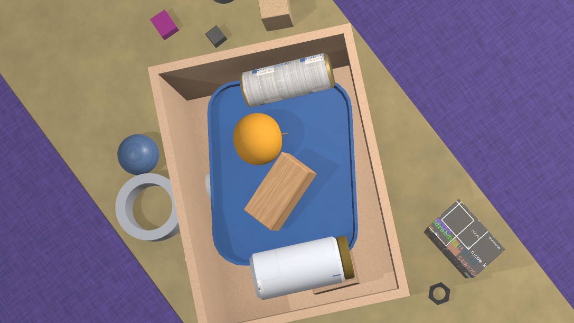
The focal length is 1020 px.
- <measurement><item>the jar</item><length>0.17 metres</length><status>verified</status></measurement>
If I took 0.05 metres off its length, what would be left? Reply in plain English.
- That would be 0.12 metres.
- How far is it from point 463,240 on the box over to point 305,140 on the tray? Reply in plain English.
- The 3D distance between point 463,240 on the box and point 305,140 on the tray comes to 0.34 metres.
